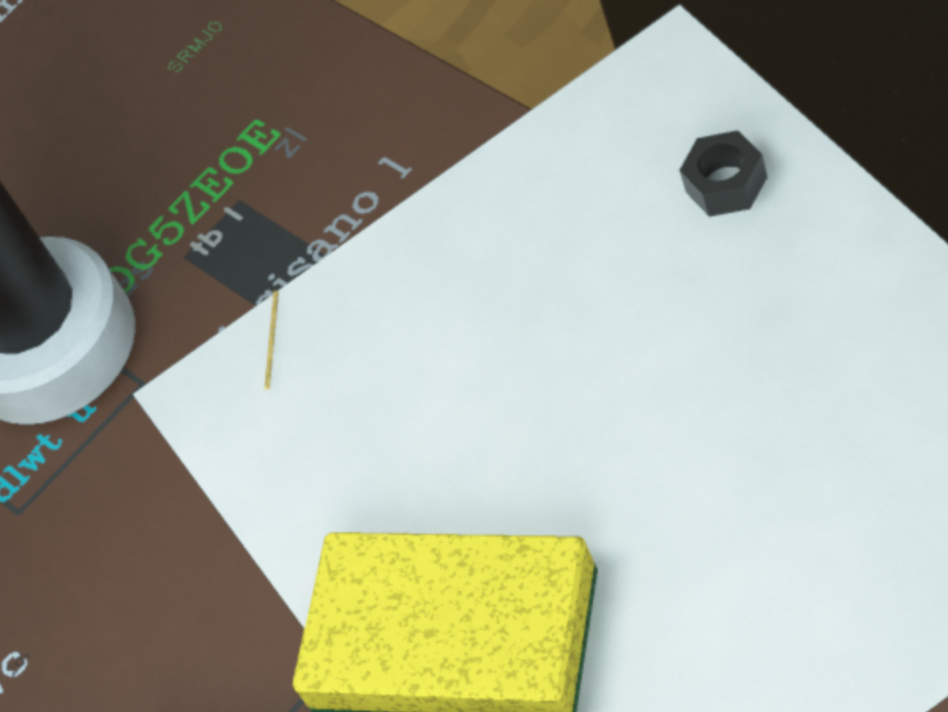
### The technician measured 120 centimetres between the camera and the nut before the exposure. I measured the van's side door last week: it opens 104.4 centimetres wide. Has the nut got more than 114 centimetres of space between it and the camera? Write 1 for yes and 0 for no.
1

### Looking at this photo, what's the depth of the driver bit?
It's 123.2 centimetres away.

